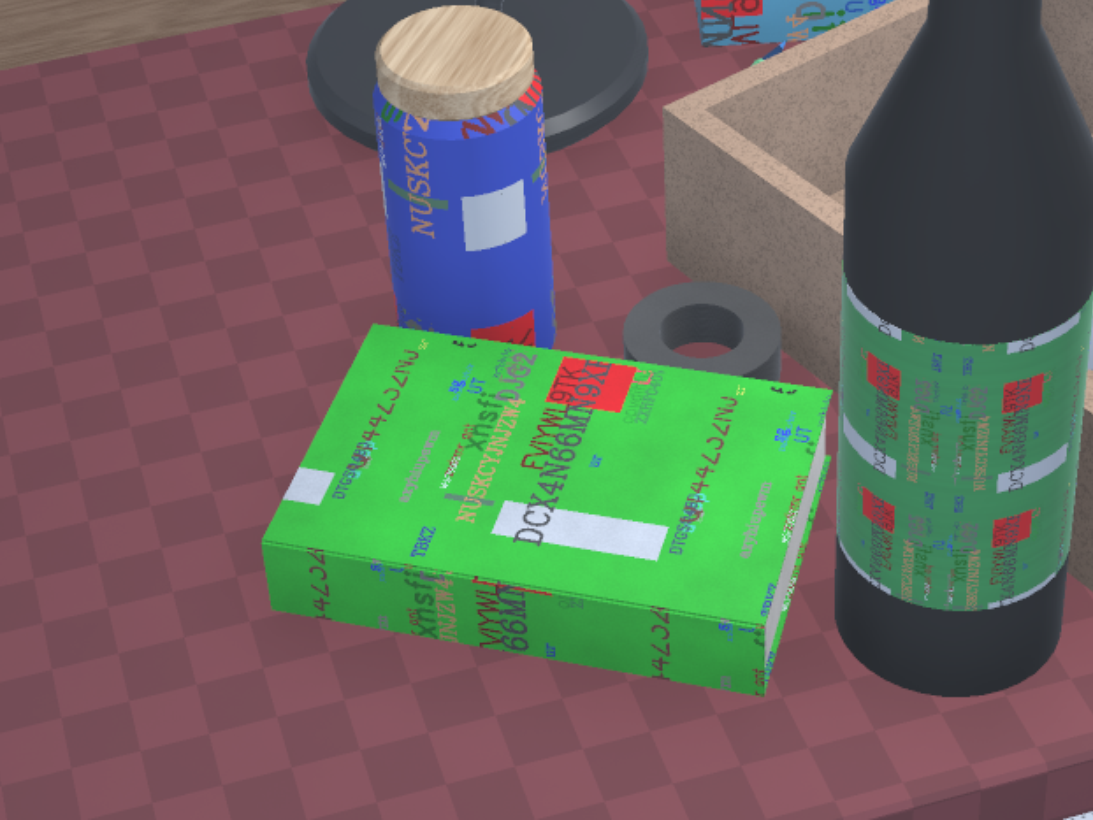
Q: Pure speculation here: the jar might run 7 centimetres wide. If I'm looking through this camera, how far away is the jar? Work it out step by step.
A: True size ≈ 5.9 cm
Endpoints: (381, 184), (544, 174)
Size in the image = √((544 − 381)² + (184 − 174)²) = 163 px
Focal length ≈ 2590 px
Depth = focal length × true size / size in the image = 2590 × 5.9 / 163 = 93.7 cm
